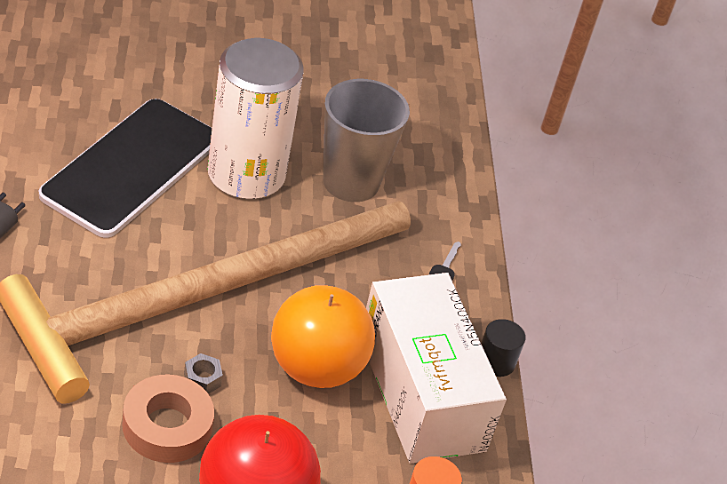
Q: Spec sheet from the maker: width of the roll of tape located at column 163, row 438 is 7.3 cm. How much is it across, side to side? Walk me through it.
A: Real span = 7.3 cm (given)
There's nothing to calculate: the width is 7.3 cm.
